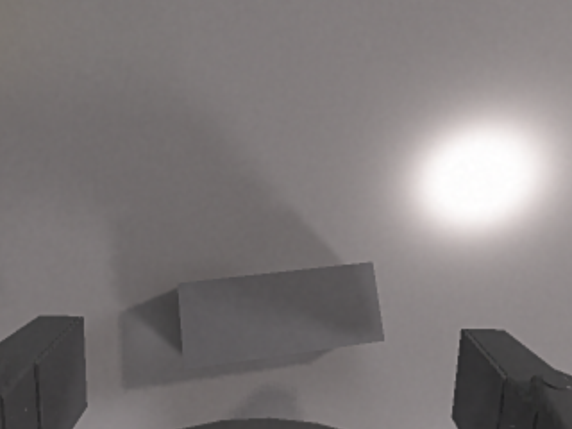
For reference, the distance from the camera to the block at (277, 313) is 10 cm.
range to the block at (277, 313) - 10 cm
